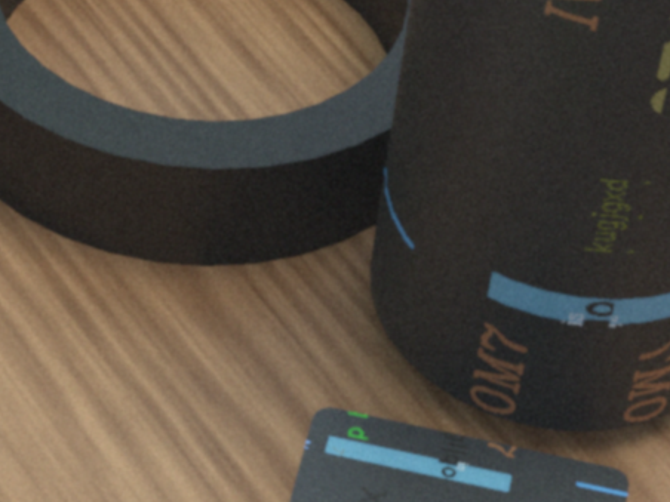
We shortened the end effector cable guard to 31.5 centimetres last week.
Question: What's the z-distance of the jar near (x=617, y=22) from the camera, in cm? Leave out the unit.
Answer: 43.1

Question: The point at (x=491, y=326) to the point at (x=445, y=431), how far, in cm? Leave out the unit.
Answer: 2.6

